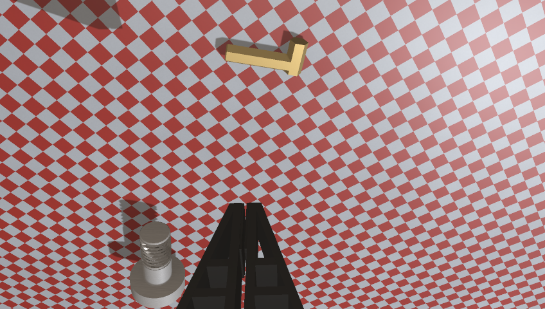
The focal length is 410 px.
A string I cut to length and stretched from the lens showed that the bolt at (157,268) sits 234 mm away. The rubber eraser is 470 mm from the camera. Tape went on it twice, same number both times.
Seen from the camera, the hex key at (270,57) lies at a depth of 175 mm.
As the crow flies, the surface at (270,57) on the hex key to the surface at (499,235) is 191 mm.
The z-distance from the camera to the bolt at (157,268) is 234 mm.
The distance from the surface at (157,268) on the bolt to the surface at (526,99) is 211 mm.
